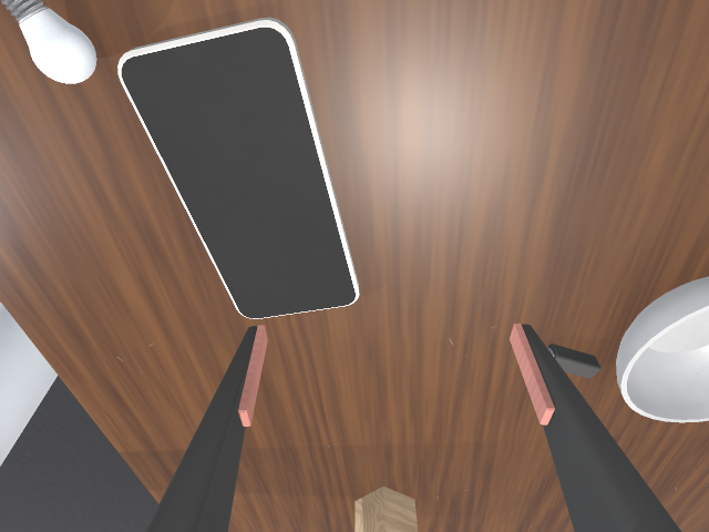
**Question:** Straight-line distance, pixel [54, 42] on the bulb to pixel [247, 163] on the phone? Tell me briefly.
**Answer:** About 78 mm apart.

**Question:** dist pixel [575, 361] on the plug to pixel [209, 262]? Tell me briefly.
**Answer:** 228 mm

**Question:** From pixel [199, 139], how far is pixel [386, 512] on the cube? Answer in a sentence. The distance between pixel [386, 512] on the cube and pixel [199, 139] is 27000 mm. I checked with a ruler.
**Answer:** That 27000 mm doesn't fit this picture. I'd estimate 346 mm.

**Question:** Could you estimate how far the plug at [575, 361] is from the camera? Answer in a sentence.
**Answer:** I'd say 279 mm.

